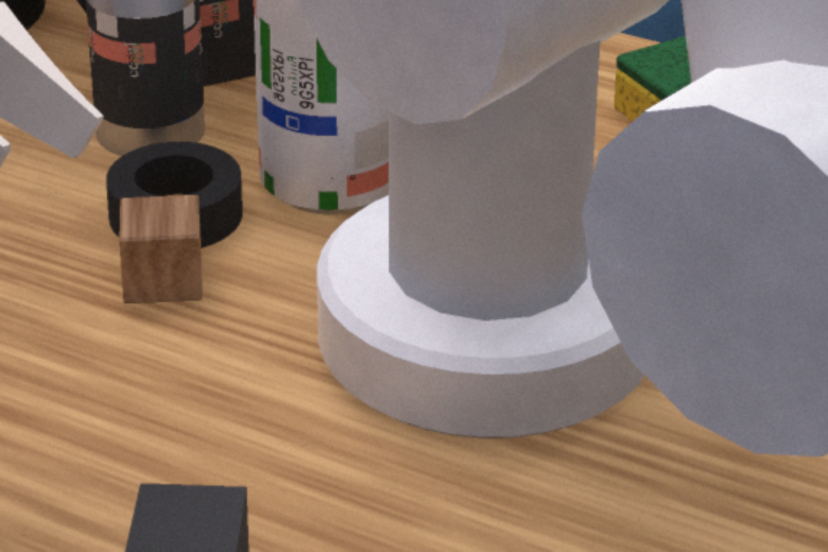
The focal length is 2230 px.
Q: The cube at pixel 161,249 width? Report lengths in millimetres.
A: Around 30 millimetres
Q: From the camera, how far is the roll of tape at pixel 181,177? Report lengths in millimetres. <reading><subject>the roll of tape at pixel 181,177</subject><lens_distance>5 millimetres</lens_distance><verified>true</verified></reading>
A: That 5 millimetres doesn't fit this picture. I'd estimate 923 millimetres.
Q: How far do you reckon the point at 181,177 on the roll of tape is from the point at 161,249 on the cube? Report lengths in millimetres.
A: Around 80 millimetres
